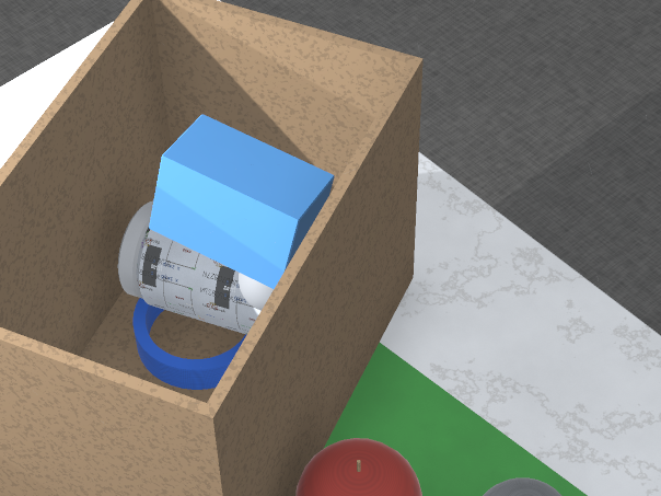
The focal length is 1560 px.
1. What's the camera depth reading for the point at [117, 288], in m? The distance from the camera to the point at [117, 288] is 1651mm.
1.651
